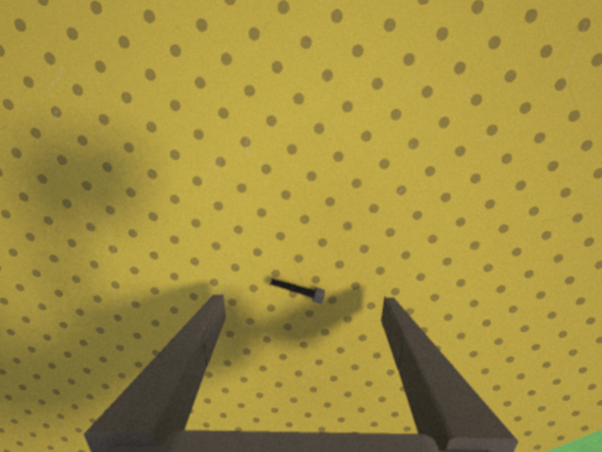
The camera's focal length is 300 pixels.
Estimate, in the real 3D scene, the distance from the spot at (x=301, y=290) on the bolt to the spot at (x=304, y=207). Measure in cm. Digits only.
4.3
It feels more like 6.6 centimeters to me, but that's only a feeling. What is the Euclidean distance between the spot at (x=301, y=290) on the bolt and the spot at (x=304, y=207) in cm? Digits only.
4.3
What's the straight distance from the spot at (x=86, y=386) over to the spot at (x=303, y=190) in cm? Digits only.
18.7
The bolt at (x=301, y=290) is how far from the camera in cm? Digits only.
15.5
